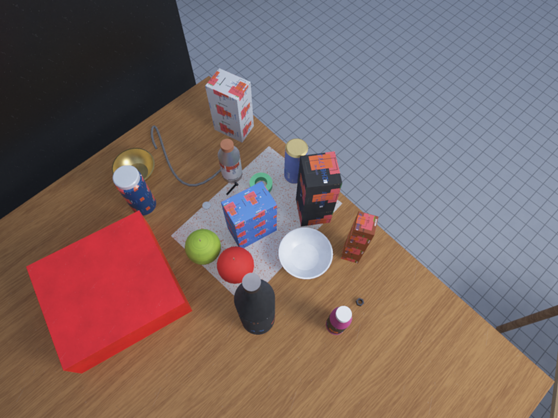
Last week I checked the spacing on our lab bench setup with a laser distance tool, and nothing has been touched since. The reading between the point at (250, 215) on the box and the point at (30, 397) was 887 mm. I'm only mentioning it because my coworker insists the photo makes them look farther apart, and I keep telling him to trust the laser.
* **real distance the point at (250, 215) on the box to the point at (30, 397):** 887 mm
